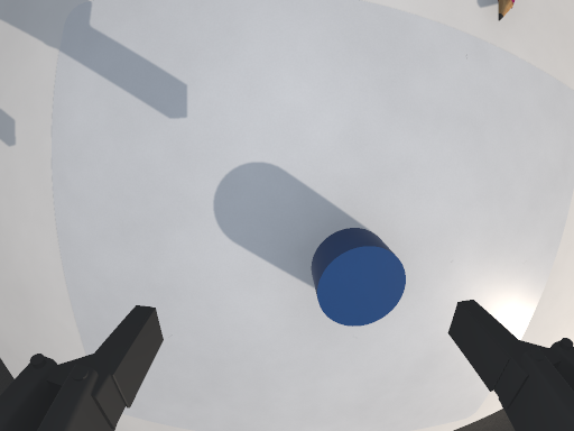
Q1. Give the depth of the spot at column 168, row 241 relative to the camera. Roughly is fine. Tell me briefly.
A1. Maybe 14cm.

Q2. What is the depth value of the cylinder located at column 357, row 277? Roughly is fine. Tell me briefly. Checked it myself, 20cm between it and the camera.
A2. According to the information above, 20cm.

